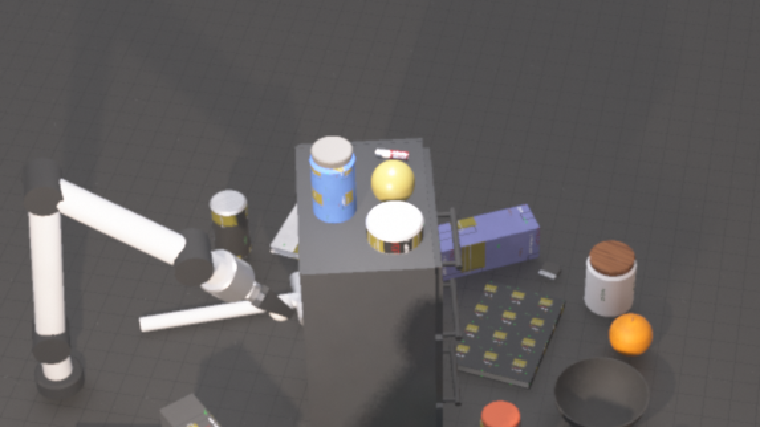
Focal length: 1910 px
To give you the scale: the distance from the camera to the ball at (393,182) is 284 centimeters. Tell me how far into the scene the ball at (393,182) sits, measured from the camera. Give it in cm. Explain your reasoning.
Distance from the camera = 284.0 cm (given)
There's nothing to calculate: the depth is 284.0 cm.
